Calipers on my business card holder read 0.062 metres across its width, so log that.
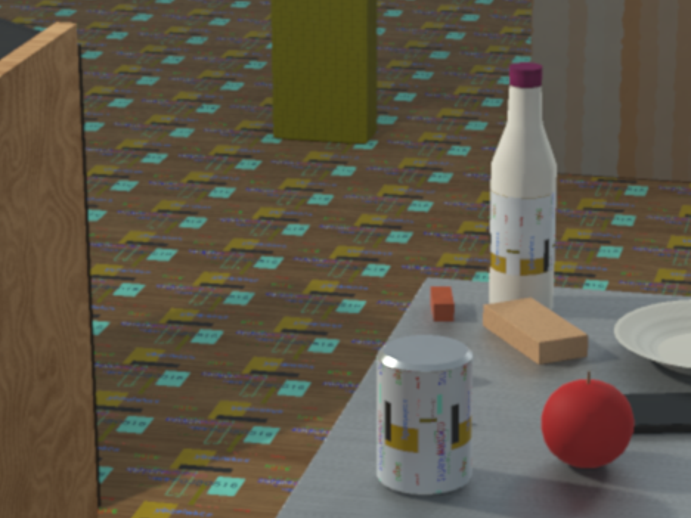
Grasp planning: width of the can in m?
About 0.07 metres.
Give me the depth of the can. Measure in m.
Its depth is about 1.97 metres.
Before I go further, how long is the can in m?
Maybe 0.13 metres.
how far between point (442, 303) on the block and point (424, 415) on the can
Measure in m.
Estimated: 0.41 metres.
